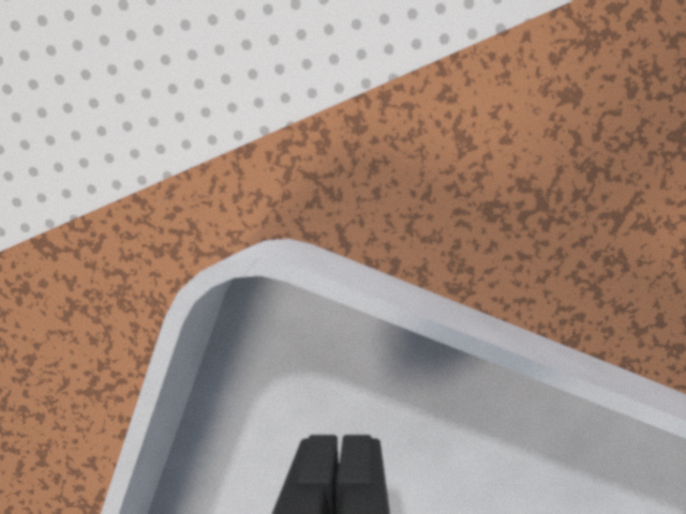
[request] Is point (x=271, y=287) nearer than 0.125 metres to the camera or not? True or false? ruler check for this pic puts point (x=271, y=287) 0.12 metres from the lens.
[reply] true
